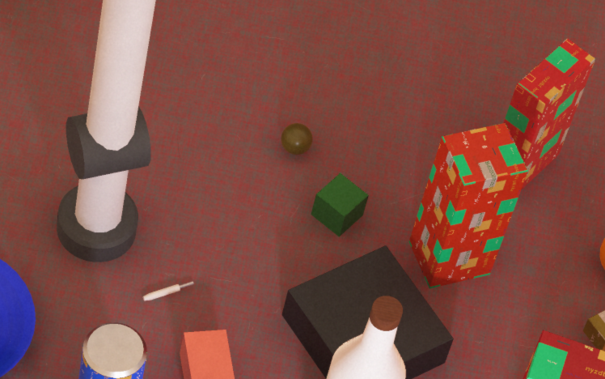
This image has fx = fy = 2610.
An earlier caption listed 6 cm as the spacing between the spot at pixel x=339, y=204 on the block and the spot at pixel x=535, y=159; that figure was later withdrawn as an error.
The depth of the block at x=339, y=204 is 290 cm.
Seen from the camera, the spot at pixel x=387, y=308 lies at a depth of 252 cm.
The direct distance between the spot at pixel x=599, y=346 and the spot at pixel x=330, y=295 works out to 31 cm.
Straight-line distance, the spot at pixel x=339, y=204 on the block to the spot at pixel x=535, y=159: 24 cm.
